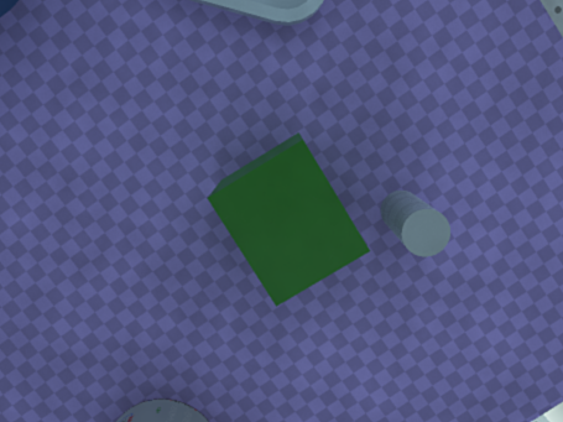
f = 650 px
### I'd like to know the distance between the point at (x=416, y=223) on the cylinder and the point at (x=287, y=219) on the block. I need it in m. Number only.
0.067

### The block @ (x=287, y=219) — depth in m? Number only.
0.328

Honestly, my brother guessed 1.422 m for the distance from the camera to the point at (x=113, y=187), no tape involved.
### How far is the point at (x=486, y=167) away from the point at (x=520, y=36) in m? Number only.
0.08

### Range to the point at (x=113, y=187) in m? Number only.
0.404

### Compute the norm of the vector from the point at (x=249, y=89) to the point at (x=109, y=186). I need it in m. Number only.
0.106

